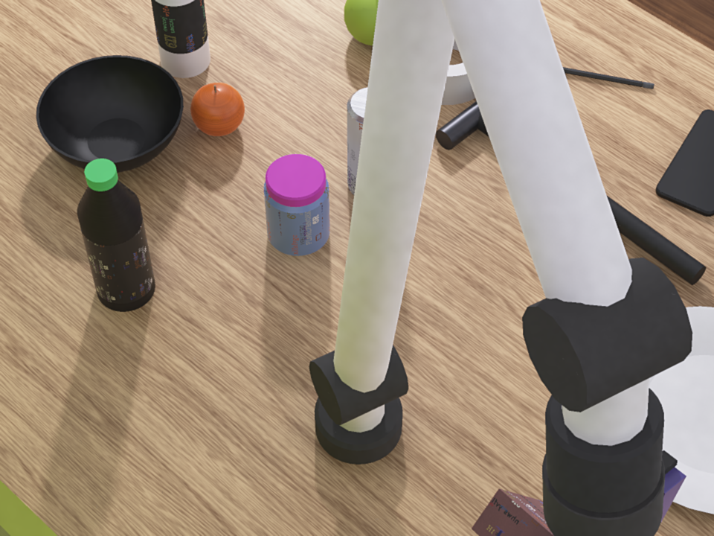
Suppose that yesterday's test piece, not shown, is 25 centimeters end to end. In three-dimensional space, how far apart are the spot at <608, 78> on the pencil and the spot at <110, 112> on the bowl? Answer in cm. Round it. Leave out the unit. 59
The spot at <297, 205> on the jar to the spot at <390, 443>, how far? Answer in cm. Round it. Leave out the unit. 27
